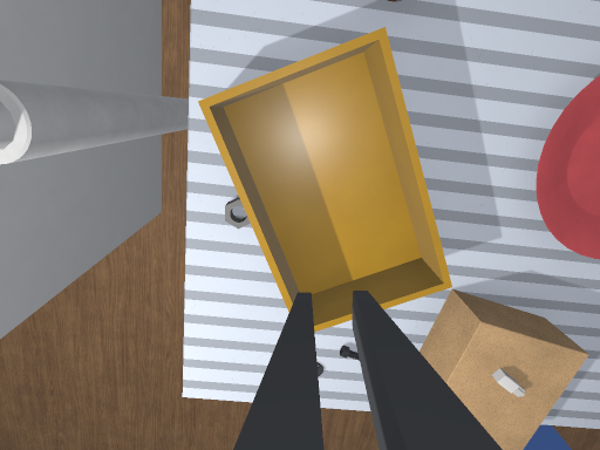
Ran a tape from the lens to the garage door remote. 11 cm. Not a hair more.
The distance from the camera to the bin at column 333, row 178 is 42.5 cm.
